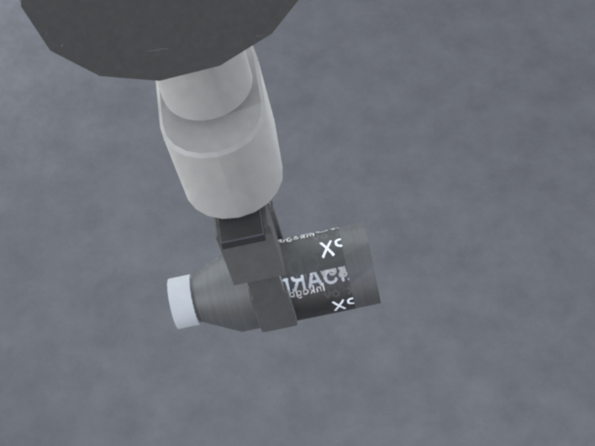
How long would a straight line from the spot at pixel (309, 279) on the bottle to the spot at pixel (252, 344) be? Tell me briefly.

Roughly 118.4 centimetres.

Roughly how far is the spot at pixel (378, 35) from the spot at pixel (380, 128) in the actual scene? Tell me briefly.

~23.1 centimetres

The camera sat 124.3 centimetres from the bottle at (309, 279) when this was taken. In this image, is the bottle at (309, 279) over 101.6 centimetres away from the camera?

Yes

